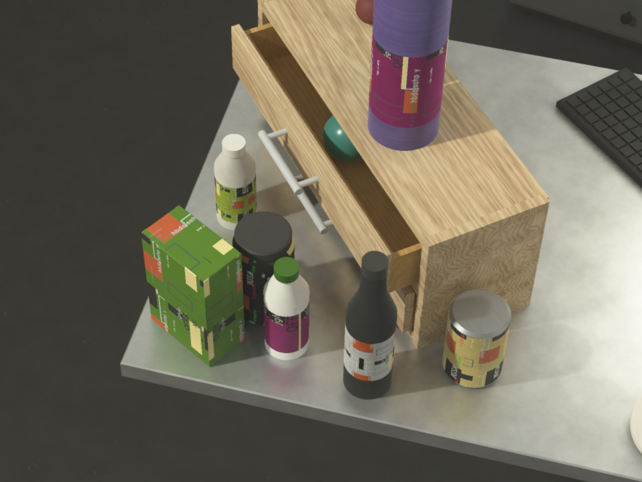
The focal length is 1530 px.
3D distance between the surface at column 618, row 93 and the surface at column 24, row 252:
4.9 feet
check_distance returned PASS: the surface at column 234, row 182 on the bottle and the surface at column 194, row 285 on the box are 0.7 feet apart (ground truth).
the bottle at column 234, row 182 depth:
6.2 feet
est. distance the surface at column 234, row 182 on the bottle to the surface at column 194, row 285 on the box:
0.7 feet
